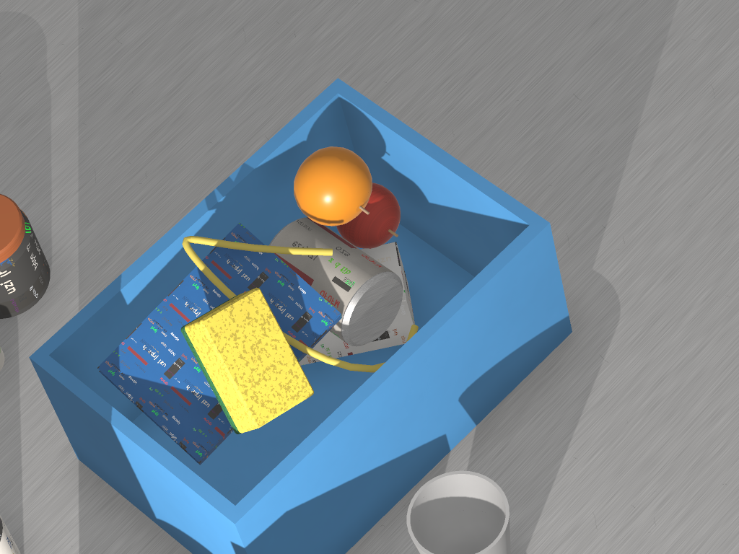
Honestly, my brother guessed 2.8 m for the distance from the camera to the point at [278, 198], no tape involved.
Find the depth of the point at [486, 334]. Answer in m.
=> 2.56 metres.
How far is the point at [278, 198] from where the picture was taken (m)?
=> The depth is 2.67 metres.
